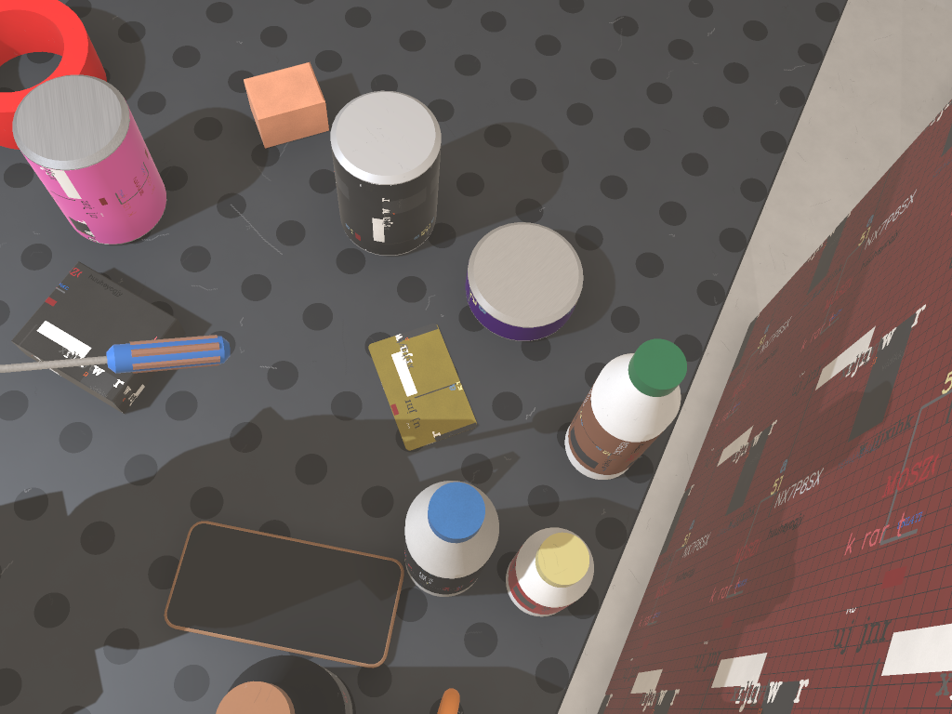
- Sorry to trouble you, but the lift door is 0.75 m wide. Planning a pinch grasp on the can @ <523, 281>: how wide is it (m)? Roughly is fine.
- 0.08 m
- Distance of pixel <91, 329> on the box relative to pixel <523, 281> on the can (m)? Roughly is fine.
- 0.3 m
